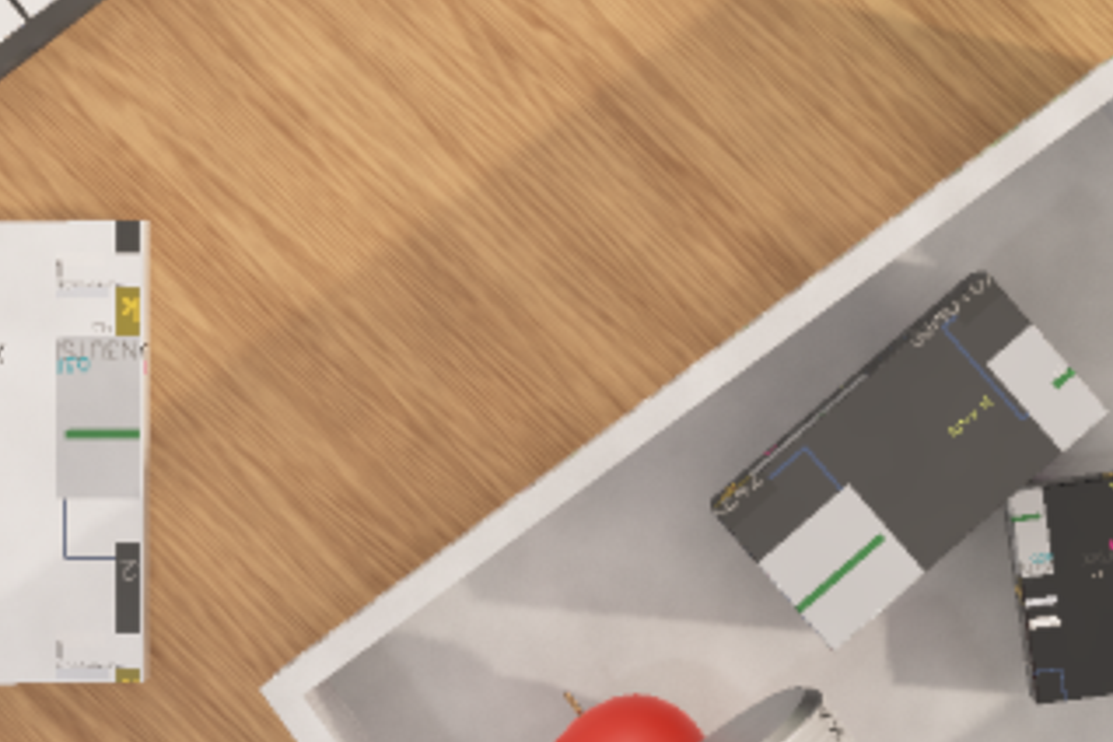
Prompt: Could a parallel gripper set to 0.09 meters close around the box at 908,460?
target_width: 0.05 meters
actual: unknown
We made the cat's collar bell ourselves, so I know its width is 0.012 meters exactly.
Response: Yes

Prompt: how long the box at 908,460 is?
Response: around 0.13 meters

